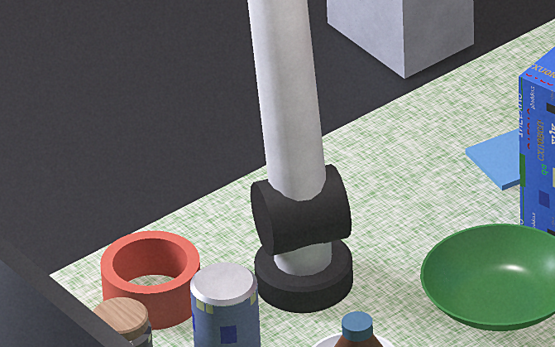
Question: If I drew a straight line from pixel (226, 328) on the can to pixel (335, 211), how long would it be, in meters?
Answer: 0.19 m.

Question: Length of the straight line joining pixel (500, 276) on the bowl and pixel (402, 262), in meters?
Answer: 0.1 m.

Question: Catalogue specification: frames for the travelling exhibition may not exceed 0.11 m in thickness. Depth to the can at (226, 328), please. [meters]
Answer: 4.73 m.

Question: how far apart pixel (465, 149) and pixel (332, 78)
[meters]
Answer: 1.29 m.

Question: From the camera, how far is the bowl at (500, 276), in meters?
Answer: 4.91 m.

